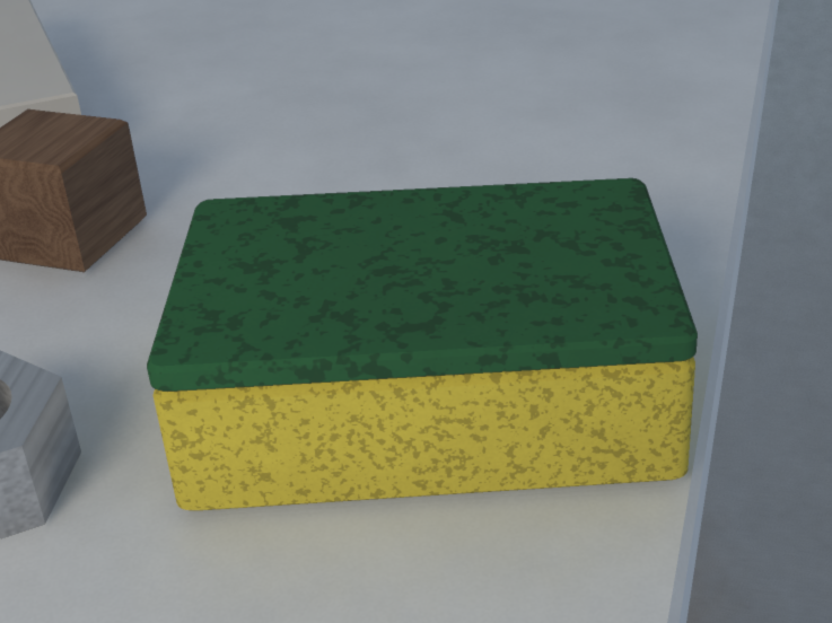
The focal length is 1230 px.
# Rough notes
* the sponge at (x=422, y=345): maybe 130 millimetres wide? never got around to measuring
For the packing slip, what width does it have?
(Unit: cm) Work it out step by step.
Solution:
Depth: about 23.4 cm
Endpoints: (149, 358), (694, 323)
Apparent size = sqrt((694 - 149)^2 + (358 - 323)^2) = 546 px
True size = depth * apparent size / focal length = 23.4 * 546 / 1230 = 10.4 cm
